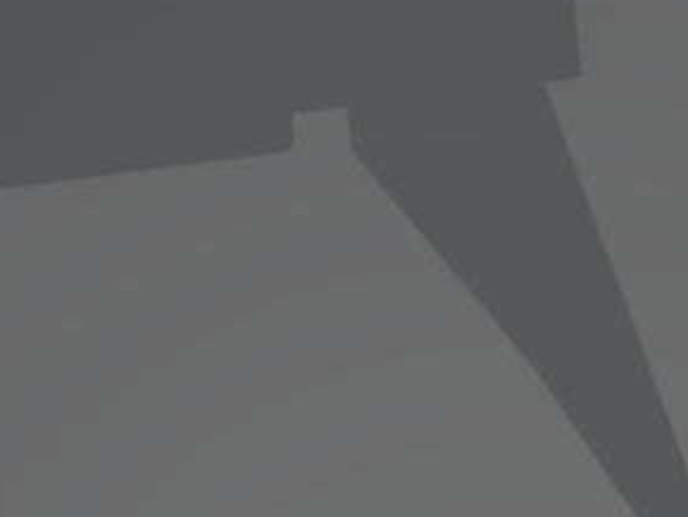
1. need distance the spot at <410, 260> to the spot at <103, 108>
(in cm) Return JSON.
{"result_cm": 4.1}
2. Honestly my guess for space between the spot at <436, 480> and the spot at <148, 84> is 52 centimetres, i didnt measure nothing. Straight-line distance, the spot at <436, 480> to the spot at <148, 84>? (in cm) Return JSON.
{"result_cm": 5.9}
